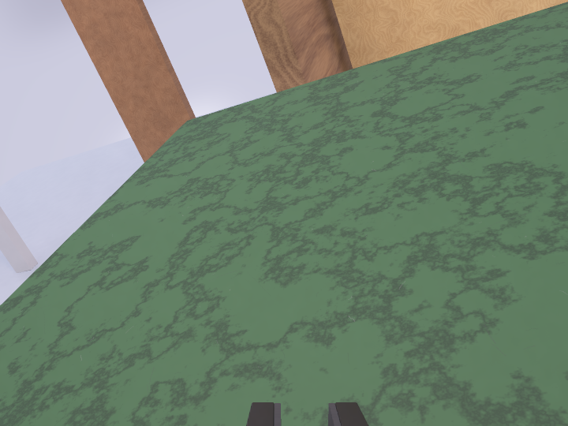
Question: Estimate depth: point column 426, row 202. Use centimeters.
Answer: 48.2 cm

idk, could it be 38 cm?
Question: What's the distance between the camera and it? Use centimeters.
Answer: 48.2 cm

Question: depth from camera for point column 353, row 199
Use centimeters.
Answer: 53.8 cm

